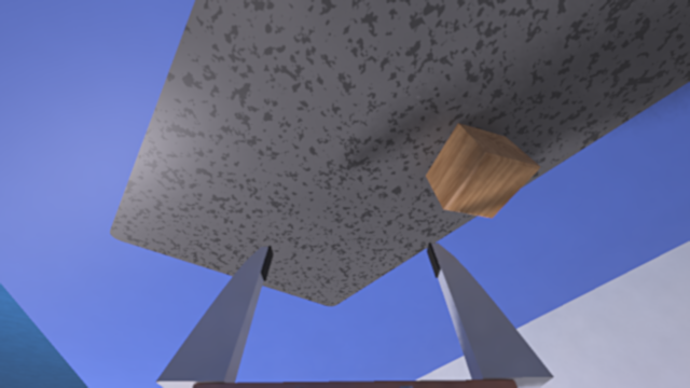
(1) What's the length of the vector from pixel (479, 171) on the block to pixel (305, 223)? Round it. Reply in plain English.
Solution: Somewhere around 13 cm.
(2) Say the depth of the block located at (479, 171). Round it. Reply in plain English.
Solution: The block located at (479, 171) sits about 13 cm away.
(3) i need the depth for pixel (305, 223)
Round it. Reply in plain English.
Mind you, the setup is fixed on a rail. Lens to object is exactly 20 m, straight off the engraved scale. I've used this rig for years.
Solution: Roughly 20 cm. The 20 m figure must have the wrong number or unit.
